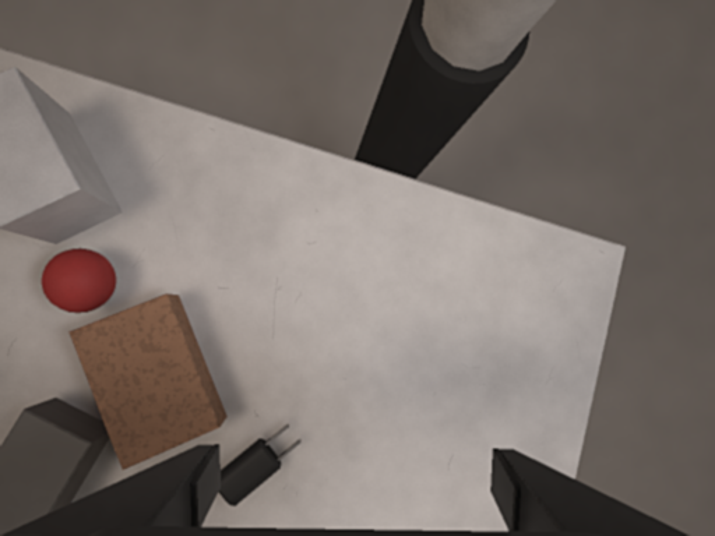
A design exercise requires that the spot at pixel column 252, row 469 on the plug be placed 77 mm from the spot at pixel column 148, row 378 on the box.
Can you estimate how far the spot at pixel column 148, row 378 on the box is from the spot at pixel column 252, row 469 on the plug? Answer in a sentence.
A straight line from the spot at pixel column 252, row 469 on the plug to the spot at pixel column 148, row 378 on the box would be 85 mm long.
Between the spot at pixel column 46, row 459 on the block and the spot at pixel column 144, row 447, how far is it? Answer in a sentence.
Taking depth into account, the spot at pixel column 46, row 459 on the block and the spot at pixel column 144, row 447 are 50 mm apart.
